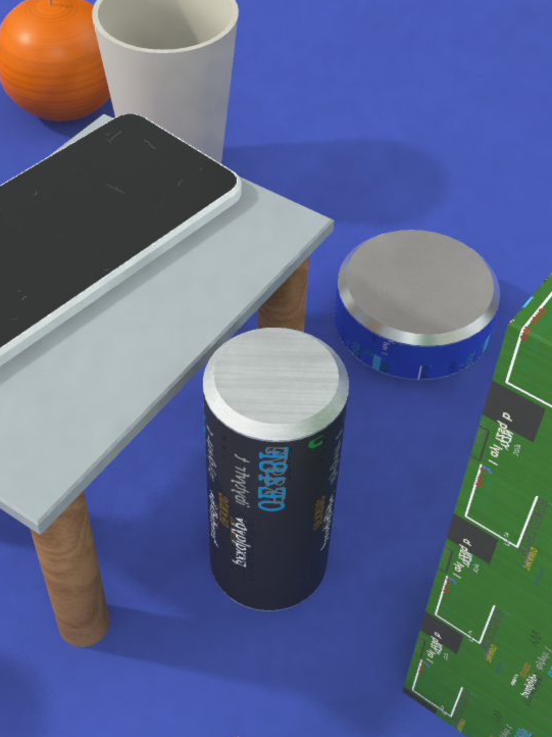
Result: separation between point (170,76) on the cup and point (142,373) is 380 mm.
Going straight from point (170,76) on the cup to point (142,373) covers 380 mm.
